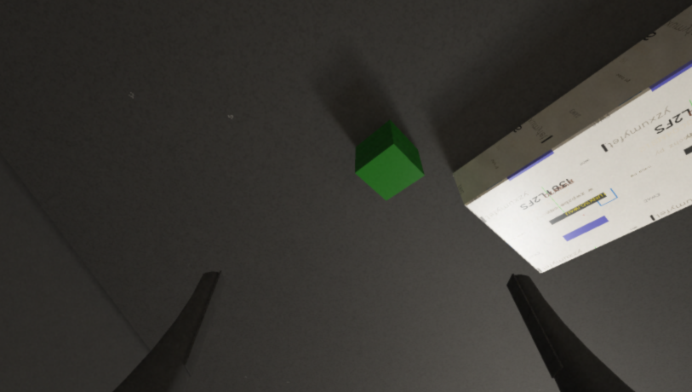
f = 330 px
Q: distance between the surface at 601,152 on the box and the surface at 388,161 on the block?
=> 9.2 cm.
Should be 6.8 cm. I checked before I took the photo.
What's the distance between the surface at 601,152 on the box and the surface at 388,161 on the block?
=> 6.8 cm.
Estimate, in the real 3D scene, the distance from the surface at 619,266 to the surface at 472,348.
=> 10.8 cm.
